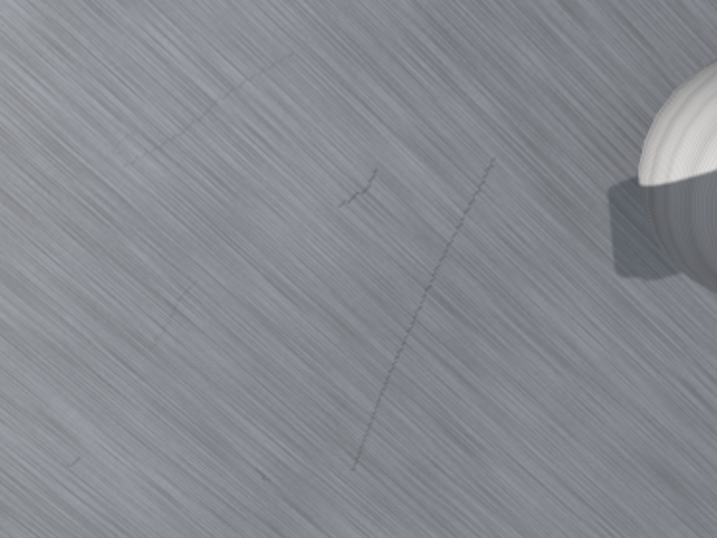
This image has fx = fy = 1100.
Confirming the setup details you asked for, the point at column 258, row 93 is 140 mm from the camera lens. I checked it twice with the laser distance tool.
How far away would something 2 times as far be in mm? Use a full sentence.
It works out to 280 mm.
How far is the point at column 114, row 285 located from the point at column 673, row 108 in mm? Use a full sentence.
As the crow flies, the point at column 114, row 285 to the point at column 673, row 108 is 72 mm.
